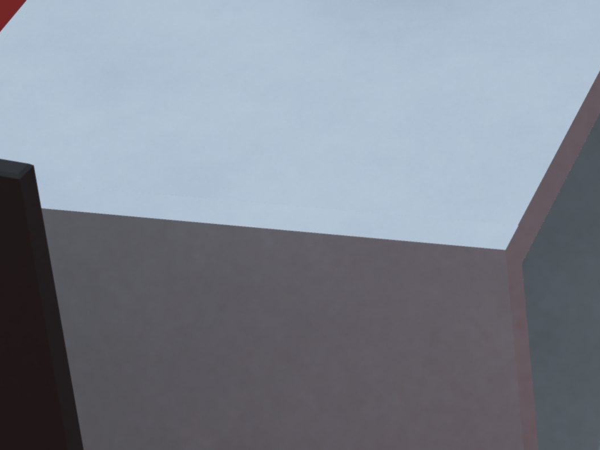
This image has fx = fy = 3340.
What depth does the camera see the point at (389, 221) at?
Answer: Around 110.6 centimetres
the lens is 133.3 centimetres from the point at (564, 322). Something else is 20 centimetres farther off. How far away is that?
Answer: 153.3 centimetres
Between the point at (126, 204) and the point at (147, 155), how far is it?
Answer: Around 3.3 centimetres
